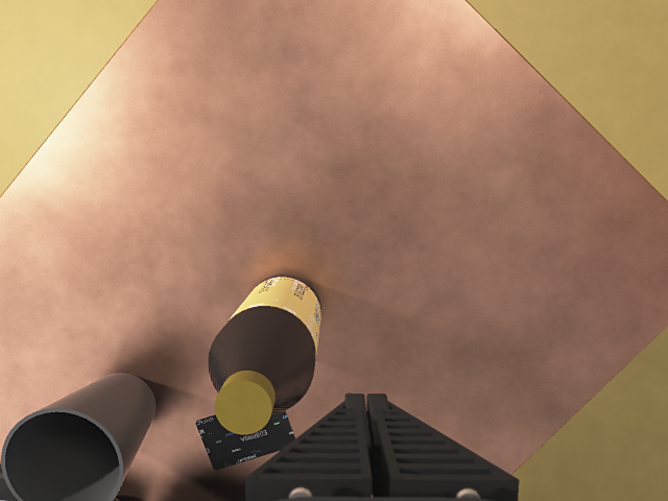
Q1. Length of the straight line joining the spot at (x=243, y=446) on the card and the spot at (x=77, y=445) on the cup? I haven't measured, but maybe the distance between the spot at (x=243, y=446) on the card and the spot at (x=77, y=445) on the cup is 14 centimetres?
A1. around 14.6 centimetres

